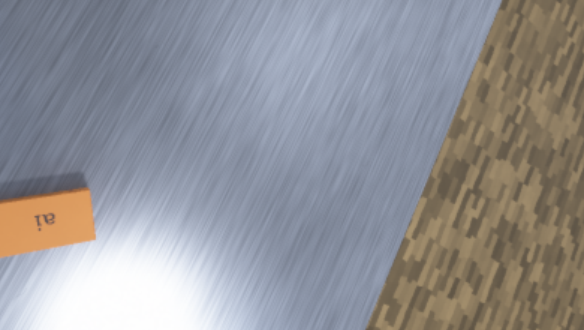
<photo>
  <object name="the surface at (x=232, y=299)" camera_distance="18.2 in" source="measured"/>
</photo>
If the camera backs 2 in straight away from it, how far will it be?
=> That would be 20.2 in.
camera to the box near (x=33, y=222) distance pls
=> 15 in from the camera.
